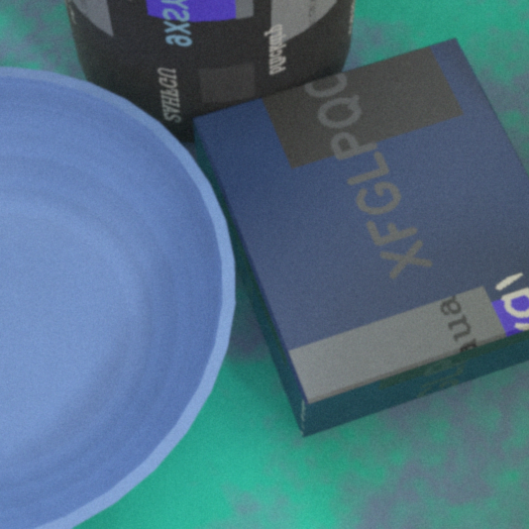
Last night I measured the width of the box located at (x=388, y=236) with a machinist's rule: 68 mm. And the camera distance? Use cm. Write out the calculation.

Real size = 6.8 cm (given)
Edges: (244, 284), (528, 176)
Size in pixels = √((528 − 244)² + (284 − 176)²) = 304 px
Focal length ≈ 1250 px
Depth = focal length × real size ÷ size in pixels = 1250 × 6.8 ÷ 304 = 28.0 cm
